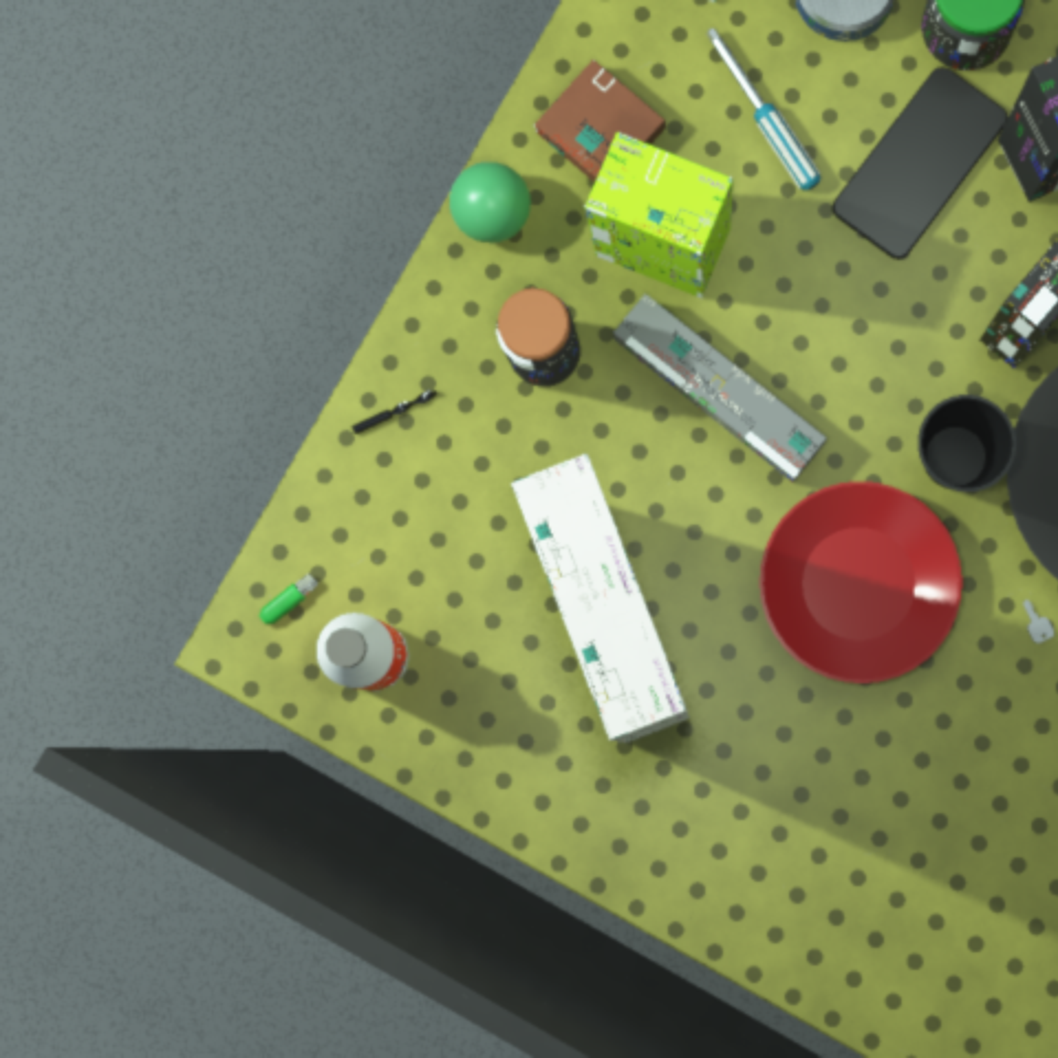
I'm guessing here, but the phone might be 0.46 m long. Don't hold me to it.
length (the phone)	0.16 m
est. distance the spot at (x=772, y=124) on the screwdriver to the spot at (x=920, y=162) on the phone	0.13 m
